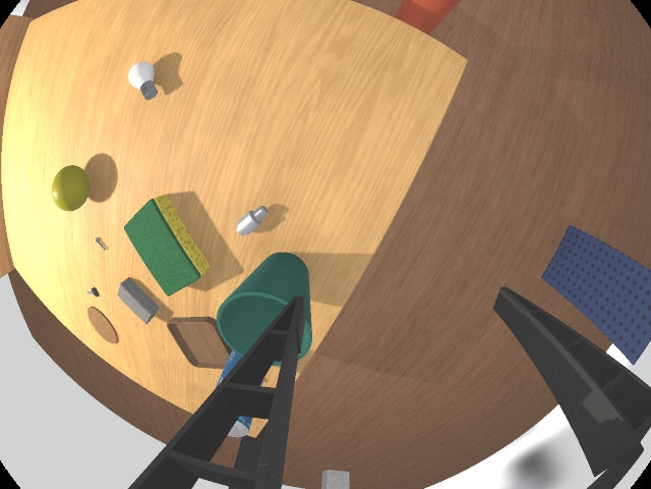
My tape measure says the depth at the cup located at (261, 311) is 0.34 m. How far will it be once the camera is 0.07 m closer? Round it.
0.27 m

